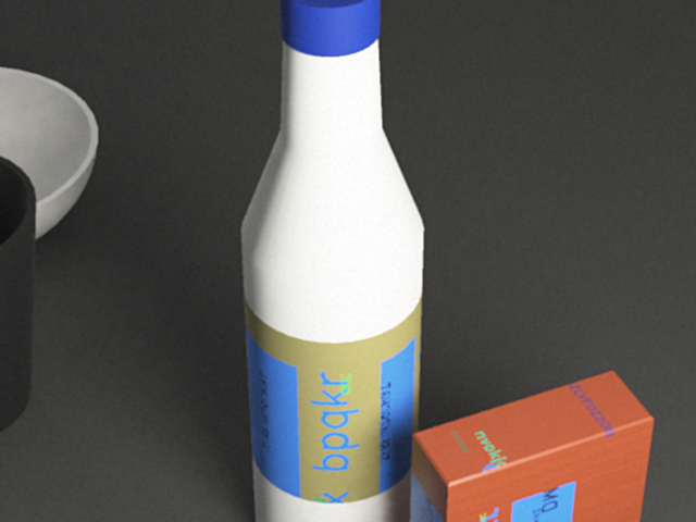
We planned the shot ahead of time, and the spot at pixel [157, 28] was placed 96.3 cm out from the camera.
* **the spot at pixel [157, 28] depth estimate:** 96.3 cm
